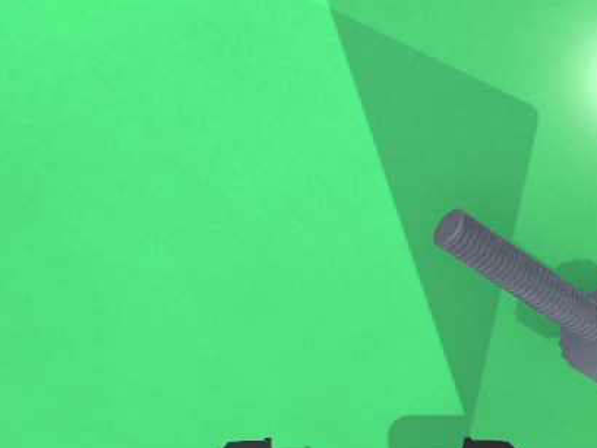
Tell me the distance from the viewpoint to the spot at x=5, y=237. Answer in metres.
0.091 m

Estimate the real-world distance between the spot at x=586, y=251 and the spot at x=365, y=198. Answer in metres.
0.035 m

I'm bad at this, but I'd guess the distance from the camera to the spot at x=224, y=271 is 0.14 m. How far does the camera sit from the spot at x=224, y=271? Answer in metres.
0.093 m

